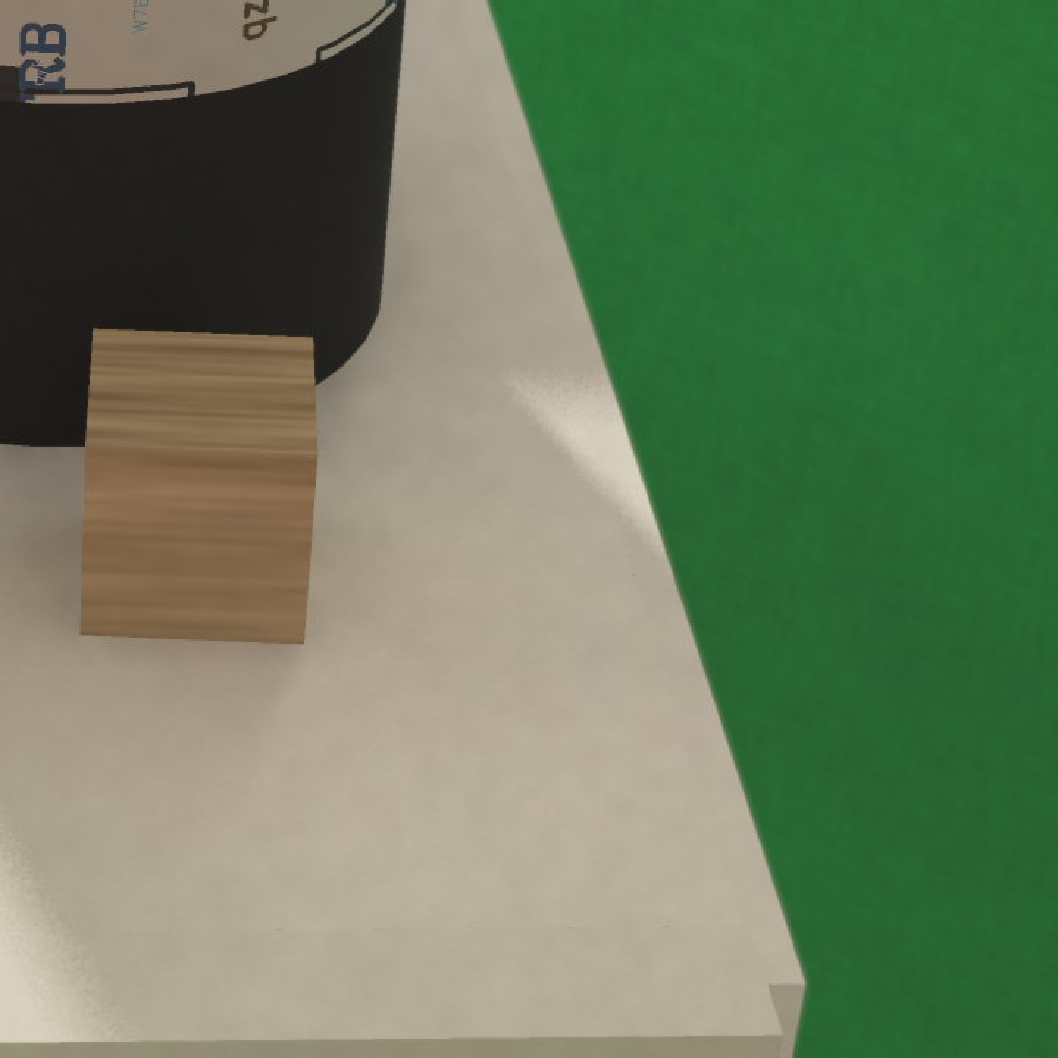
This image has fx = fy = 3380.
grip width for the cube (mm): 22
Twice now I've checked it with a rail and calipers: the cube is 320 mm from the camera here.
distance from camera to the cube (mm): 320
